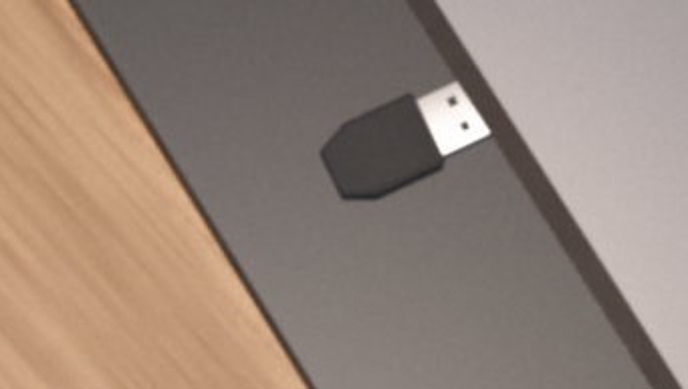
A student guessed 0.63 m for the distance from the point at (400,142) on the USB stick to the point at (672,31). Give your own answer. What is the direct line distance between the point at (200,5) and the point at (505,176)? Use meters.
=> 0.07 m.
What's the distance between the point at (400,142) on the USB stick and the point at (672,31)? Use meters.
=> 0.31 m.
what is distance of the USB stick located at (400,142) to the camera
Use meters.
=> 0.72 m.
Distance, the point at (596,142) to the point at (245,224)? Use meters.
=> 0.32 m.
